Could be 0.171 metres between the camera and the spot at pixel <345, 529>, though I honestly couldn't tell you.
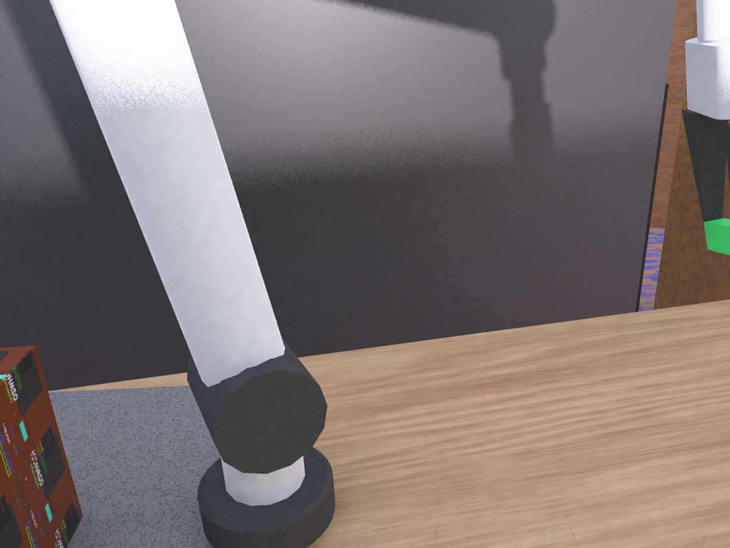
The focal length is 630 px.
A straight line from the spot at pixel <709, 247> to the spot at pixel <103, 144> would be 0.802 metres long.
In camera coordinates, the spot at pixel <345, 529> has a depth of 0.477 metres.
